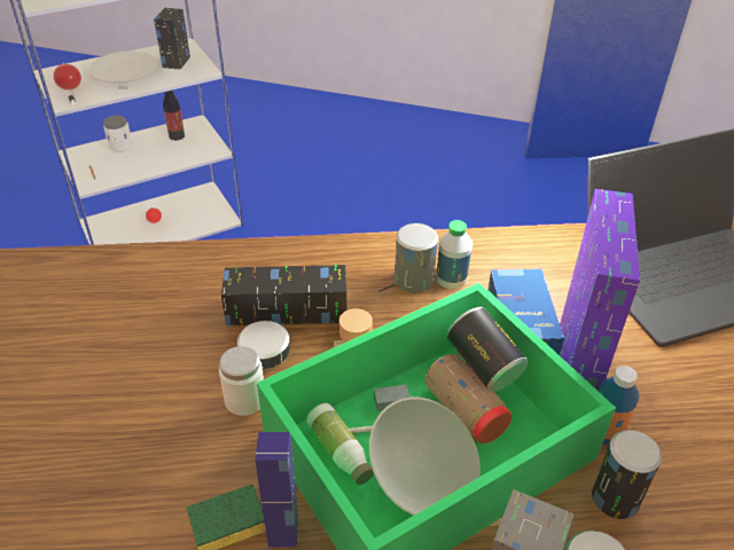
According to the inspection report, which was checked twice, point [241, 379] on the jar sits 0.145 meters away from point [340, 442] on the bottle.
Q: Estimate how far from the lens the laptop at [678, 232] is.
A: 1.231 meters
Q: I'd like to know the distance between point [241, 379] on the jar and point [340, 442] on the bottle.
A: 0.145 meters
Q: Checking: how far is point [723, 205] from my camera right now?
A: 1.243 meters
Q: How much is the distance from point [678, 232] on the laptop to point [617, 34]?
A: 1.471 meters
